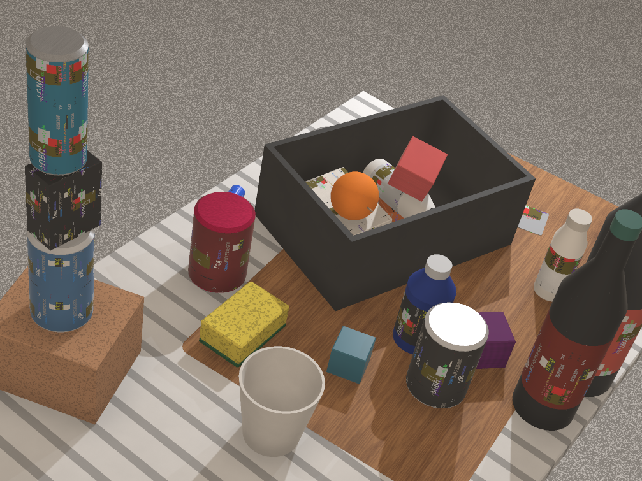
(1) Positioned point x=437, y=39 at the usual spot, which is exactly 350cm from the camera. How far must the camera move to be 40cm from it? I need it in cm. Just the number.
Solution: 310
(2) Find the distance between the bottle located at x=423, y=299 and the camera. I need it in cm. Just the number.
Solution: 120.2
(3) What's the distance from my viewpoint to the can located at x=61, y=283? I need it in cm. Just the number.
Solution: 103.3
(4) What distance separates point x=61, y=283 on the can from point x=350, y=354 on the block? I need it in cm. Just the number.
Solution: 33.4
